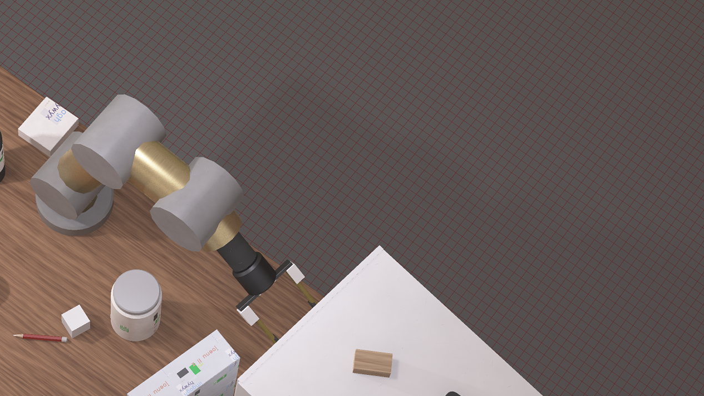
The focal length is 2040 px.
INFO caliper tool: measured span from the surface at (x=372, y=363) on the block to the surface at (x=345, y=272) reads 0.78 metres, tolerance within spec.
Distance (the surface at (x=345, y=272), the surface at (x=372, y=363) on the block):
0.78 metres.
